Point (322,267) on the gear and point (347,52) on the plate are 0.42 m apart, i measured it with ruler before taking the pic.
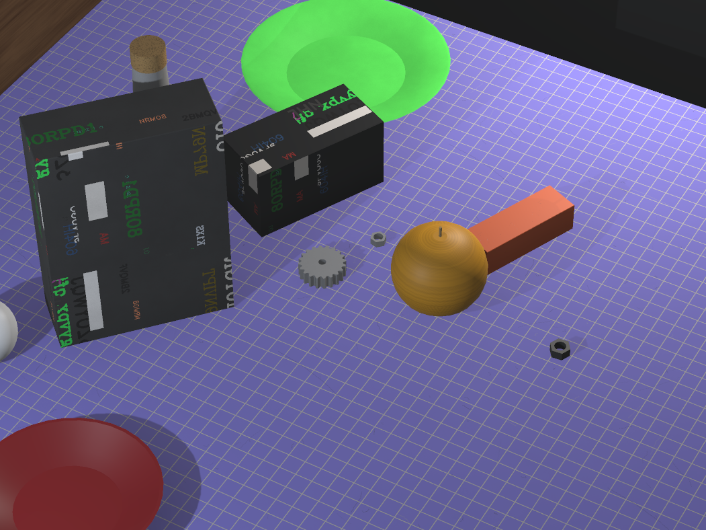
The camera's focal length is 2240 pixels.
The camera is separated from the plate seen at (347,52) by 2.96 m.
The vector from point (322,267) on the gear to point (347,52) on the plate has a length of 0.42 m.
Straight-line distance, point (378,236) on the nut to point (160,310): 0.29 m.
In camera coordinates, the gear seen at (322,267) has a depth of 2.65 m.
